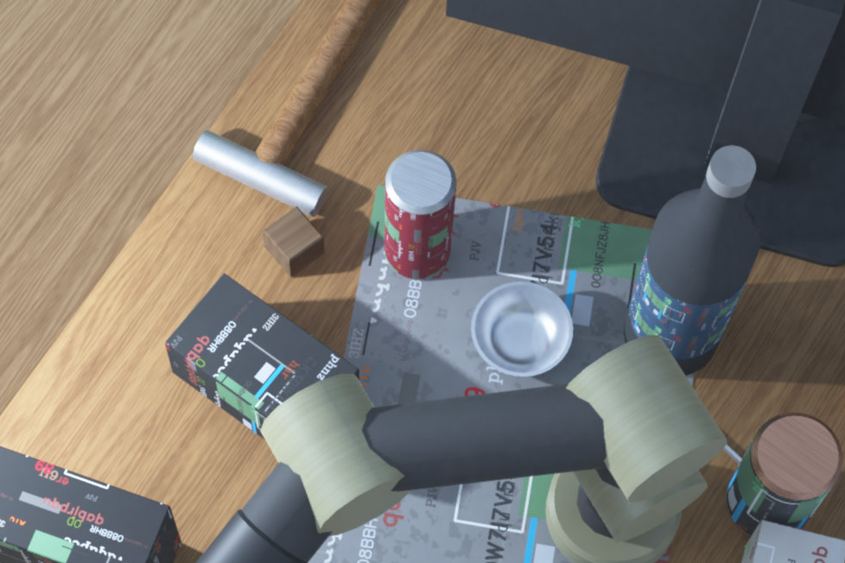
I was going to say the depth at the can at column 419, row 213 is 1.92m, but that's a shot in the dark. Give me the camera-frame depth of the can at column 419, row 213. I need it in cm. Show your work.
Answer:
Real size ≈ 5.1 cm
Opposite edges: (385, 213), (453, 215)
Size in pixels = √((453 - 385)² + (215 - 213)²) = 68 px
Focal length ≈ 2090 px
Depth = focal length × real size / size in pixels = 2090 × 5.1 / 68 = 156.8 cm
